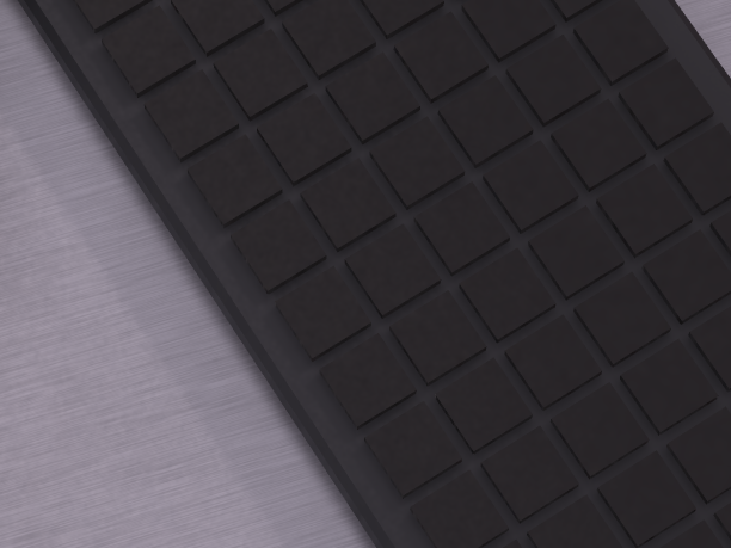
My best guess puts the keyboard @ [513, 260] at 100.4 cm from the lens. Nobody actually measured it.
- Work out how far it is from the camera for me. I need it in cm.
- 76.5 centimeters
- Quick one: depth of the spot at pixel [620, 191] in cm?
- 77 centimeters
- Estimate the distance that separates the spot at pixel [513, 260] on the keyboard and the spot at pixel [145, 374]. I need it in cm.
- 8.9 centimeters
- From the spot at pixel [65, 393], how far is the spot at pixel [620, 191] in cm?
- 13.7 centimeters
